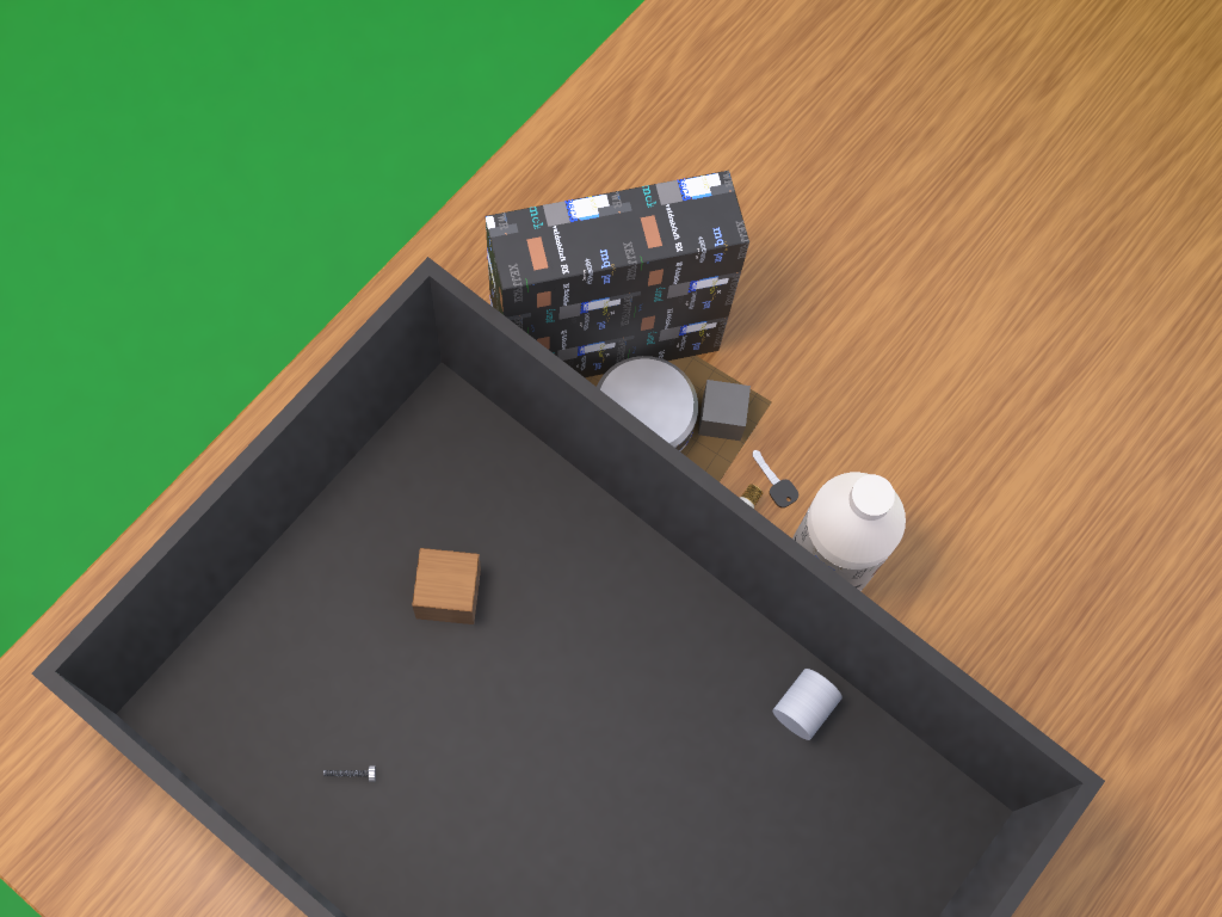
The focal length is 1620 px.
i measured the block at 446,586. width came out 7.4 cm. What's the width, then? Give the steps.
True size ≈ 7.4 cm, as given
Answer: 7.4 cm
